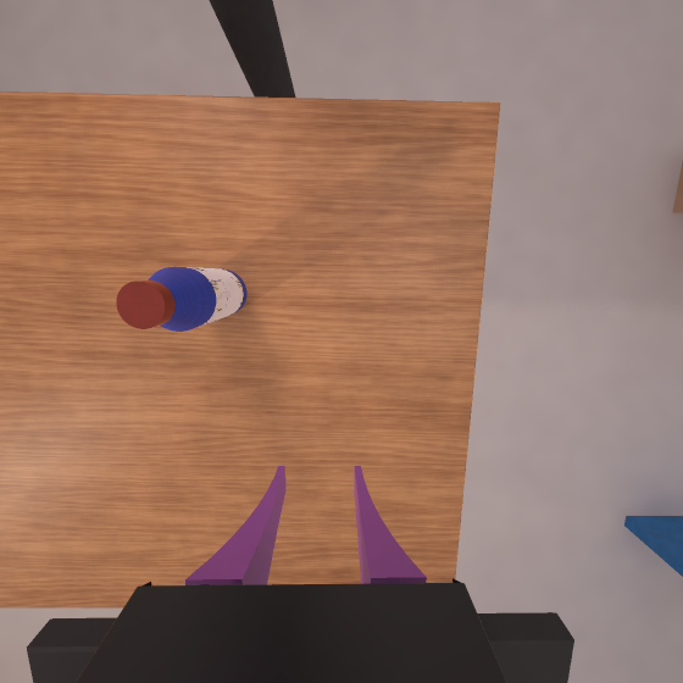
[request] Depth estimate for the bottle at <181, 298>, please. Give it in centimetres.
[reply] Roughly 23 cm.
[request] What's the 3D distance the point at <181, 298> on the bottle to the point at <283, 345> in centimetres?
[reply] Roughly 15 cm.
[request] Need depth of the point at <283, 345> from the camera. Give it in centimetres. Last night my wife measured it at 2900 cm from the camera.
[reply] It looks closer to 38 cm, so I'd double-check that 2900 cm.
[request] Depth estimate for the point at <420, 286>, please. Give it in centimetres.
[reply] Roughly 37 cm.
